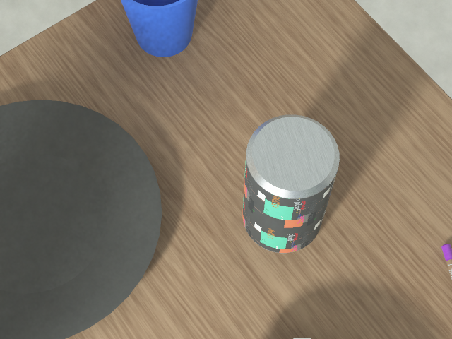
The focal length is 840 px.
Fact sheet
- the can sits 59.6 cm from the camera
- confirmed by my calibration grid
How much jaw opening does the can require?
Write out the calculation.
Distance ≈ 59.6 cm (as stated)
Edge pixels: (244, 181), (333, 186)
Span in pixels = √((333 − 244)² + (186 − 181)²) = 89 px
Real span = distance × span in pixels ÷ focal length = 59.6 × 89 ÷ 840 = 6.3 cm
